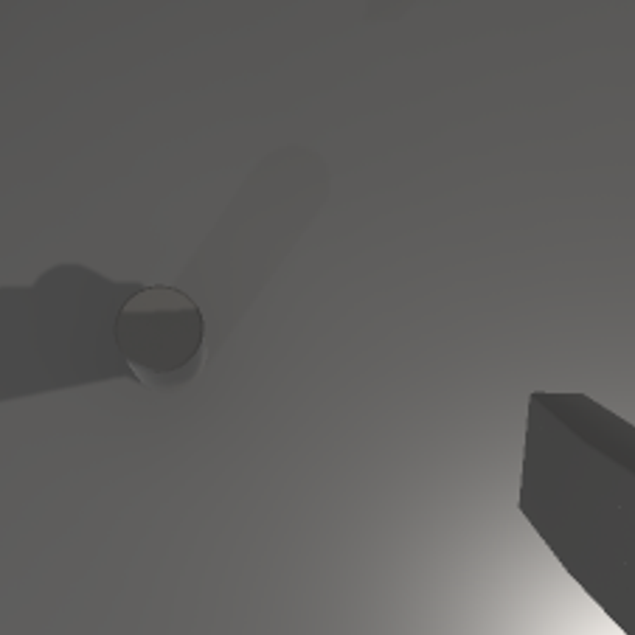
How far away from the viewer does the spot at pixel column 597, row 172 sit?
289 millimeters
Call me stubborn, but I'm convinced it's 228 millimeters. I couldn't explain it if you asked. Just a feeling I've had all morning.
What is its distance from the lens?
289 millimeters
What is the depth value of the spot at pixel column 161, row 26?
281 millimeters
